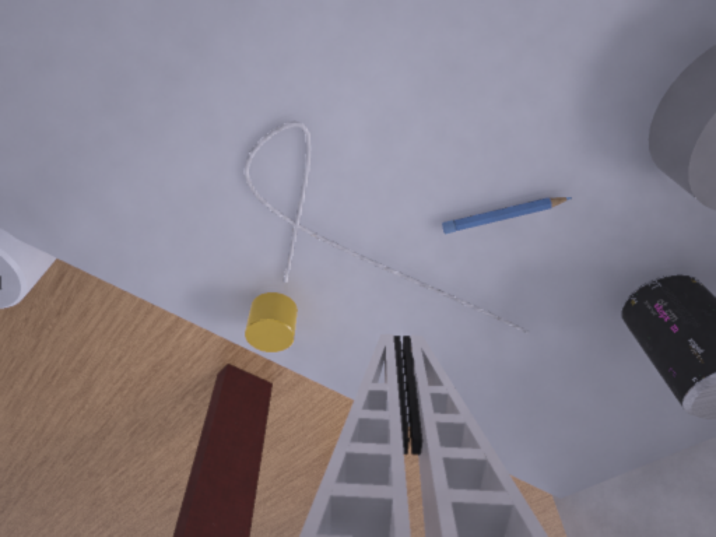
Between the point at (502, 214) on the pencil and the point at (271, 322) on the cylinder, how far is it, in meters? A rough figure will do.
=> 0.21
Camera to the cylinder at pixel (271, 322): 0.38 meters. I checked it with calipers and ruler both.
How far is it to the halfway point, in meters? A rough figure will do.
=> 0.19
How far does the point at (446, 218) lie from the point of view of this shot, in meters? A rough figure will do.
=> 0.36
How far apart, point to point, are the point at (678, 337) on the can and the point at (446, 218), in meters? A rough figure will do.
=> 0.22
